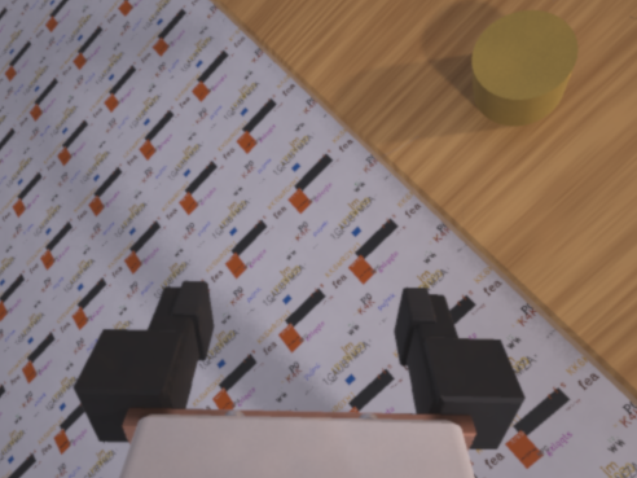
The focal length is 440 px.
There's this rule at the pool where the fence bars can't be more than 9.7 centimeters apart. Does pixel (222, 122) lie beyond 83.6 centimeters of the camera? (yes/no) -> yes
